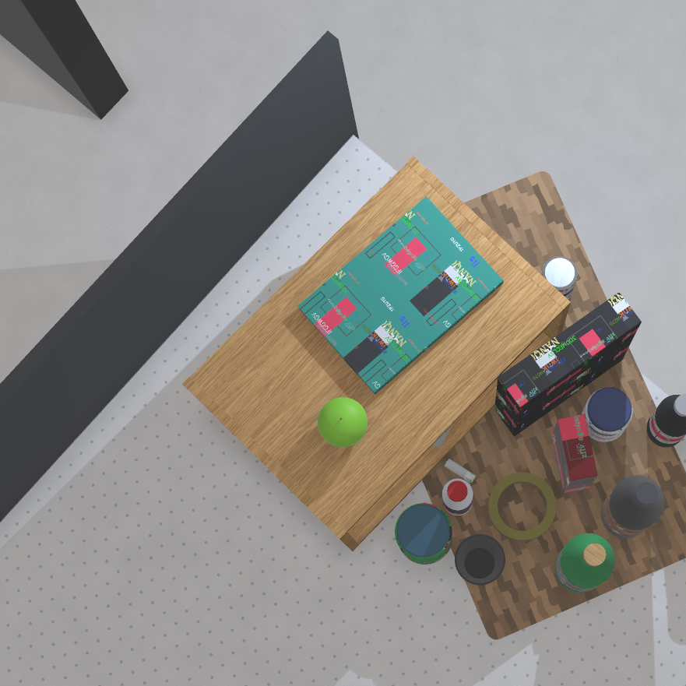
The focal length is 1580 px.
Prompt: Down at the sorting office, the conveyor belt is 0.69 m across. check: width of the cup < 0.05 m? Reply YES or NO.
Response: NO

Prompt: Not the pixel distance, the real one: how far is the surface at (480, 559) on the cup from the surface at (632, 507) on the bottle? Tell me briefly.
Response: 0.32 m or so.

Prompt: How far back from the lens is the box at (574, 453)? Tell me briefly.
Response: It's 2.29 m away.

